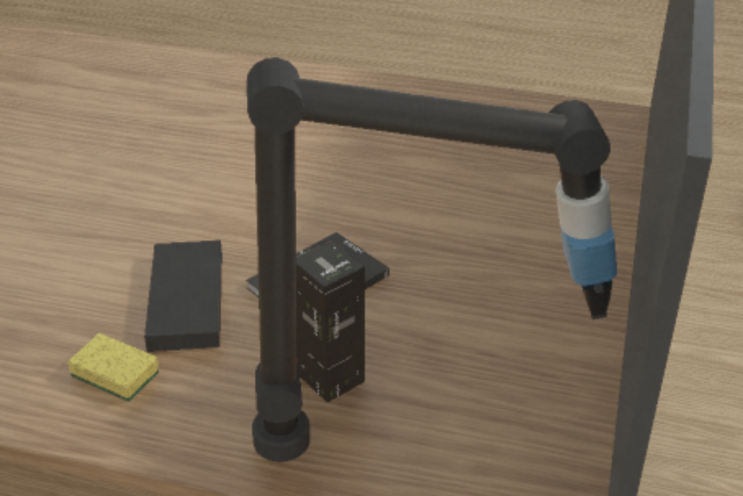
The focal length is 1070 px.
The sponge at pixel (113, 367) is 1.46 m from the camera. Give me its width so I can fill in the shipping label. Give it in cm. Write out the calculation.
Distance = 146.0 cm, as given
Edge pixels: (103, 390), (123, 344)
Apparent size = sqrt((123 - 103)**2 + (390 - 344)**2) = 50 px
Real size = distance * apparent size / focal length = 146.0 * 50 / 1070 = 6.8 cm
